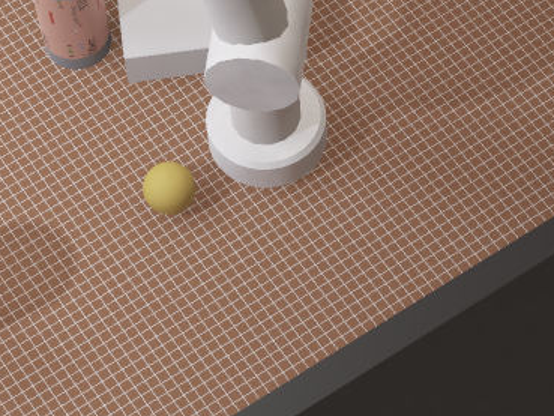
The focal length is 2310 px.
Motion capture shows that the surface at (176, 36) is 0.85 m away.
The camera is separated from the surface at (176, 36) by 0.85 m.
